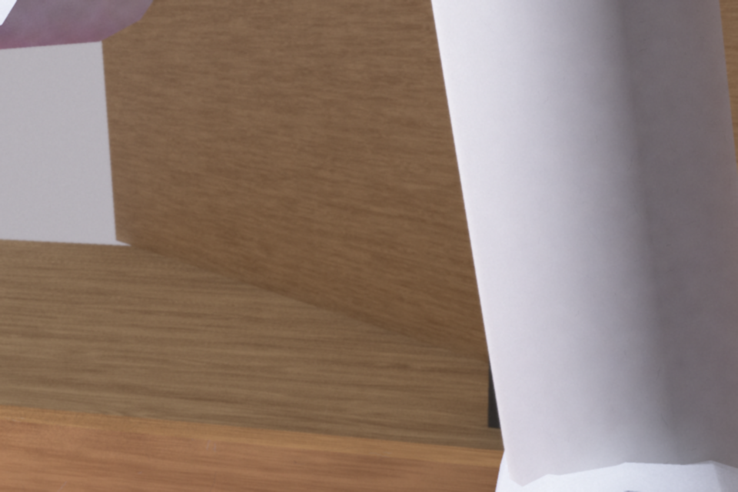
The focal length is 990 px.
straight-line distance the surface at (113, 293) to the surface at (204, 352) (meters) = 0.9
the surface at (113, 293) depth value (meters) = 4.18
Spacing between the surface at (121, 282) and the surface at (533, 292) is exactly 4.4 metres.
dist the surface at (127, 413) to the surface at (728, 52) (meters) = 2.03
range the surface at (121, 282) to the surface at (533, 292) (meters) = 4.4
